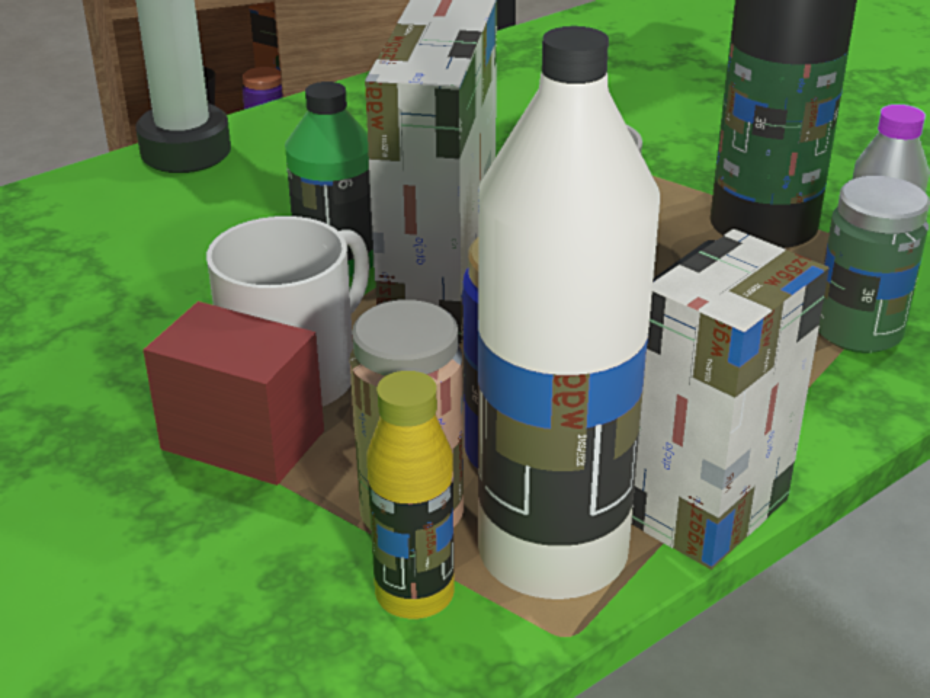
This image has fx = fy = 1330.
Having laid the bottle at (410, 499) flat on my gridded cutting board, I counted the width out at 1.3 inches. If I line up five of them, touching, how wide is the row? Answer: It works out to 6.5 inches.
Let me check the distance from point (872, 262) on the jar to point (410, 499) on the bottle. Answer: It comes to 11.7 inches.
